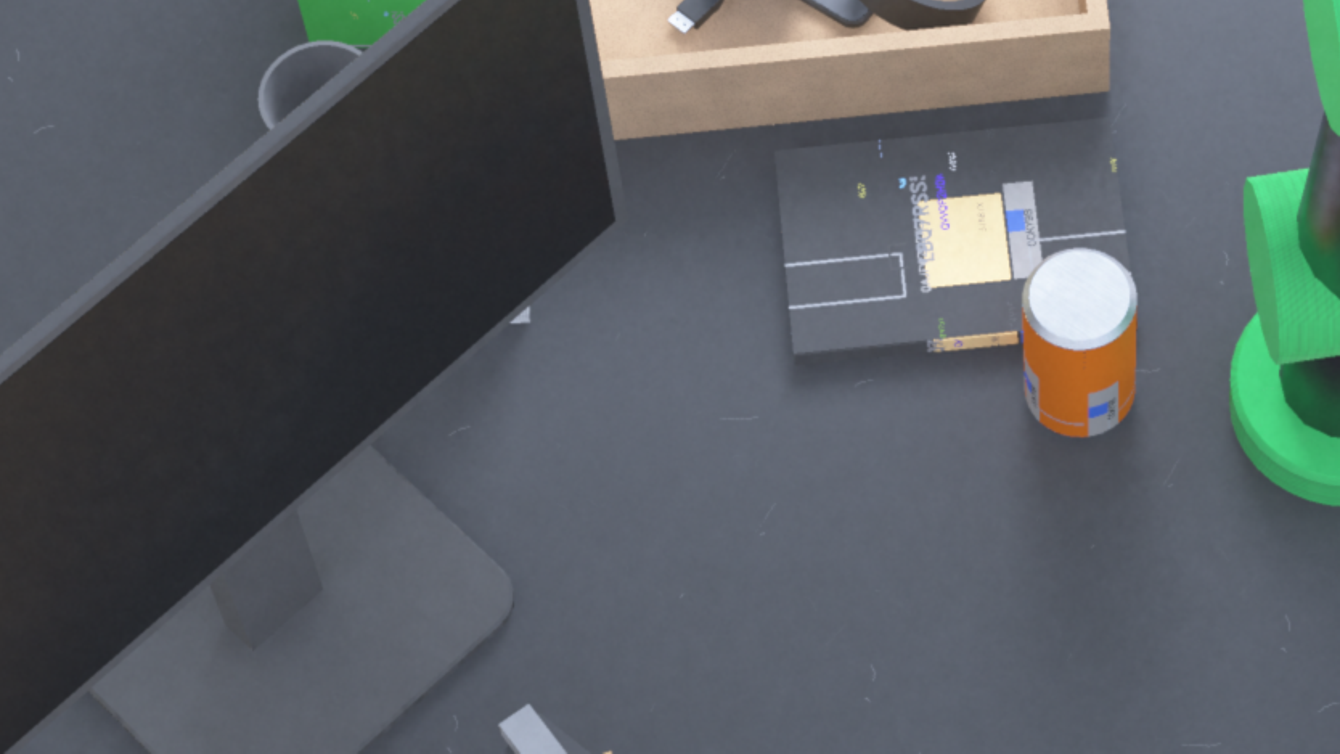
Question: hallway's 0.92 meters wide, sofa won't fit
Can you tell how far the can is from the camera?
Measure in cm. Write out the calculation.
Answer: Real span: about 6.4 cm
Edges: (1024, 343), (1135, 343)
Apparent span = 1135 - 1024 = 111 px
Focal length: about 4710 px
Distance = focal length * real span / apparent span = 4710 * 6.4 / 111 = 271.6 cm
